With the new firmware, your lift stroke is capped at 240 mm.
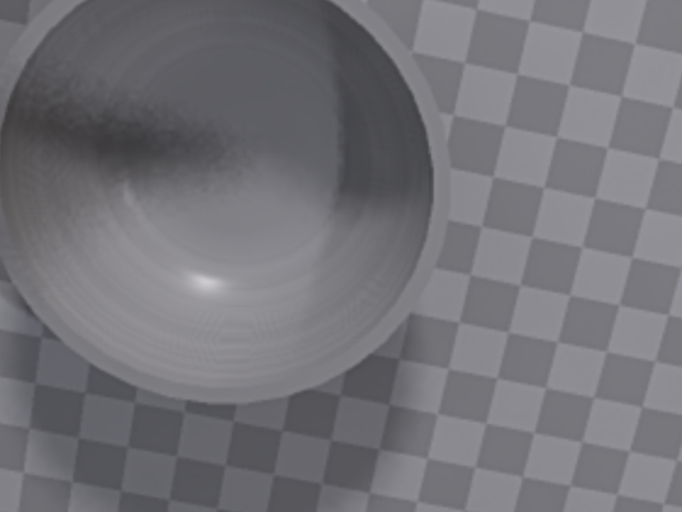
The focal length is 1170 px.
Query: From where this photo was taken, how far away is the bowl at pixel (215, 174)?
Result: About 221 mm.
